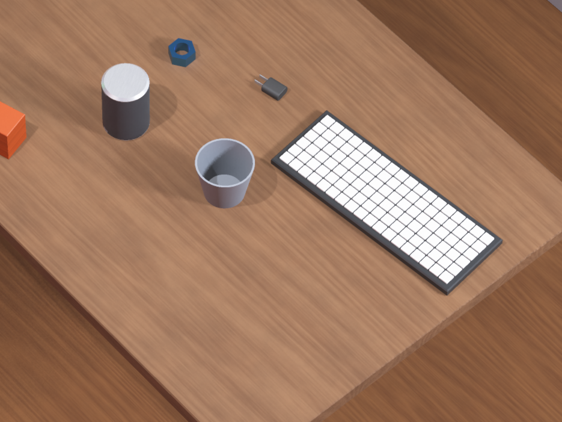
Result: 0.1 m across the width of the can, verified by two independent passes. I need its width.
0.1 m
